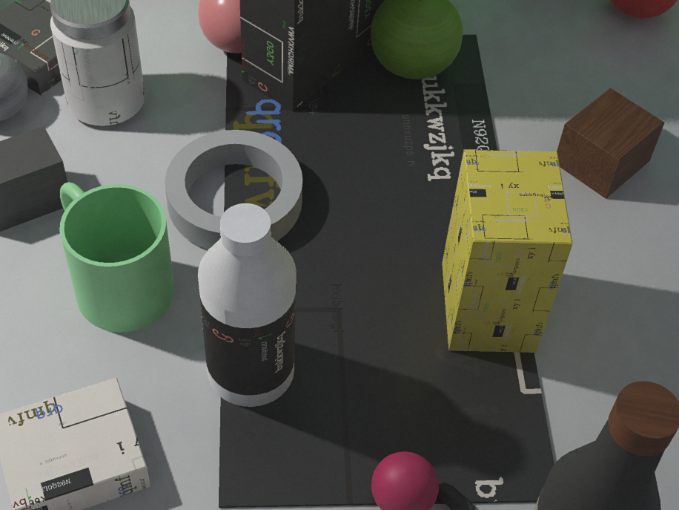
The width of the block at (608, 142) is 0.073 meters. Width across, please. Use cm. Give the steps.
Real size: about 7.3 cm (given)
There's nothing to calculate: the width is 7.3 cm.
